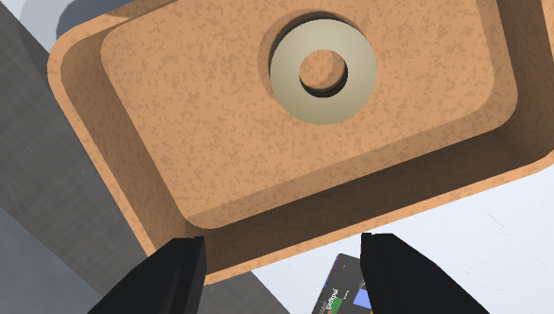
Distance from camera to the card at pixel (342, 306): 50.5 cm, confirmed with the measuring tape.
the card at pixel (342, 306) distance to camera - 50.5 cm
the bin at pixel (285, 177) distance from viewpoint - 45 cm
